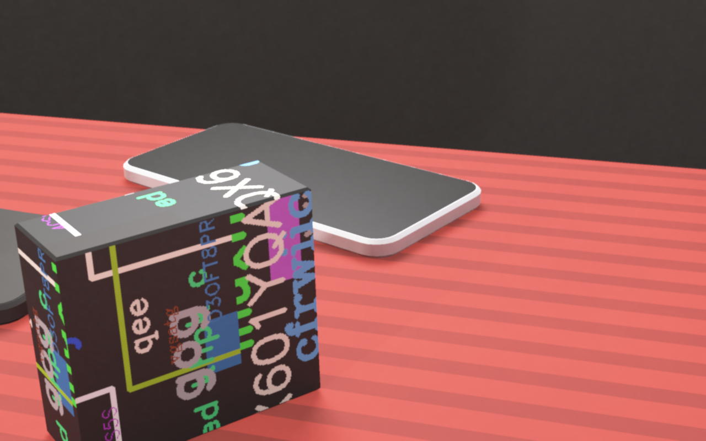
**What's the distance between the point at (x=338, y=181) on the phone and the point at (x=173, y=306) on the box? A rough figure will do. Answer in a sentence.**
The straight-line distance between the point at (x=338, y=181) on the phone and the point at (x=173, y=306) on the box is 19cm.

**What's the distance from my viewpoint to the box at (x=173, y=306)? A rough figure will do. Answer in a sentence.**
The box at (x=173, y=306) is at a depth of 32cm.

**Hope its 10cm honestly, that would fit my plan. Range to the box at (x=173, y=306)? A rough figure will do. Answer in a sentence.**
The range from the camera to the box at (x=173, y=306) is 32cm.

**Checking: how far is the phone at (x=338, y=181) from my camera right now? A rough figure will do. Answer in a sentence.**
Seen from the camera, the phone at (x=338, y=181) lies at a depth of 51cm.

